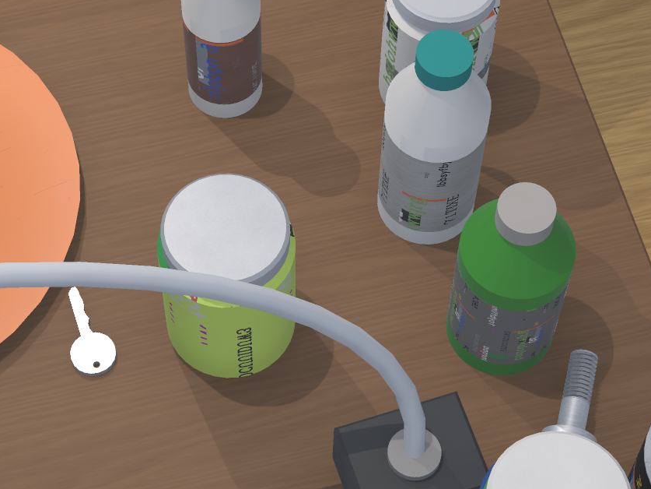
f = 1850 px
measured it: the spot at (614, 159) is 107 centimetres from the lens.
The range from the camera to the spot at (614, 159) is 107 centimetres.
